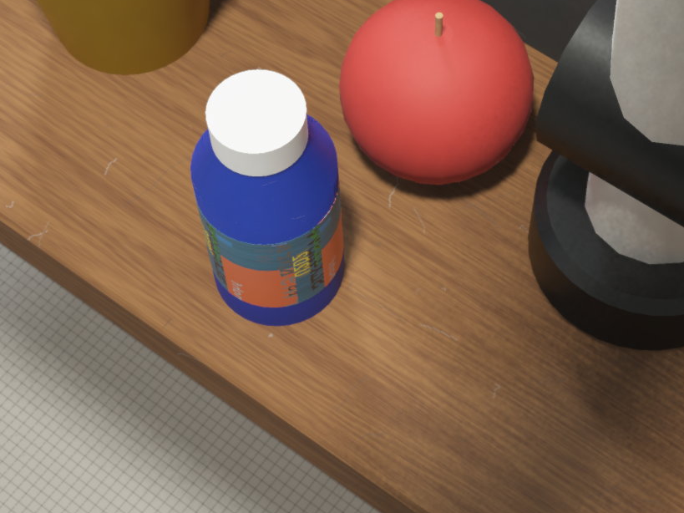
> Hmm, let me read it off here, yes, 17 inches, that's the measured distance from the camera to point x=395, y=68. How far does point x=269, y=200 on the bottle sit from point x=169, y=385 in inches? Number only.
36.7
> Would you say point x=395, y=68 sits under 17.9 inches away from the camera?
Yes.
